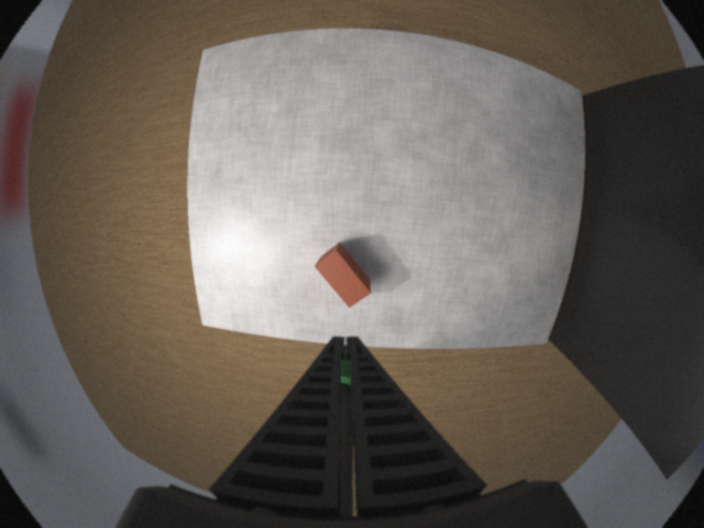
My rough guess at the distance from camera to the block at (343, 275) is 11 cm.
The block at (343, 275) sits 36 cm from the camera.
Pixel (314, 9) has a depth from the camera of 86.6 cm.
